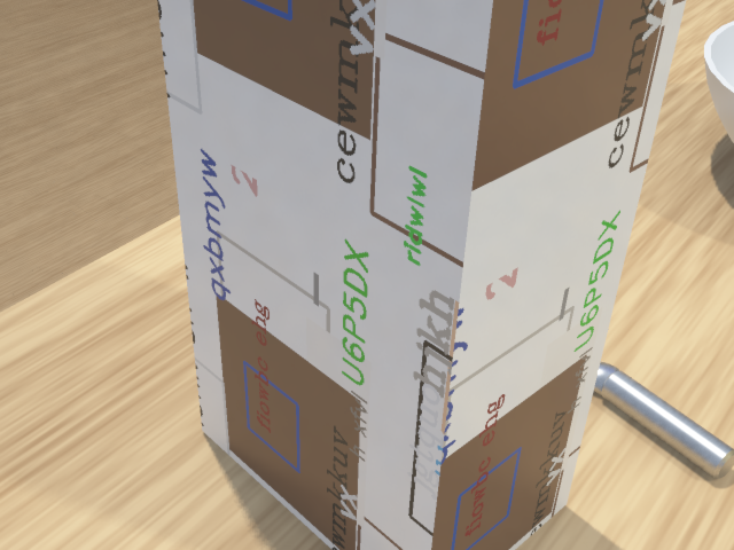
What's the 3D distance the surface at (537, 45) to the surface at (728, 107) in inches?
10.7
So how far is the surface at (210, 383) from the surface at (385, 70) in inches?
5.4
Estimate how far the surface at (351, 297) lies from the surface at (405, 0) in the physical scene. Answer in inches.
2.7
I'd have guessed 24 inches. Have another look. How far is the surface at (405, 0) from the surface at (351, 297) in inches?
2.7
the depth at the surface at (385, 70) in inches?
6.3
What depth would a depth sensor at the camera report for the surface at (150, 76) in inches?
95.3
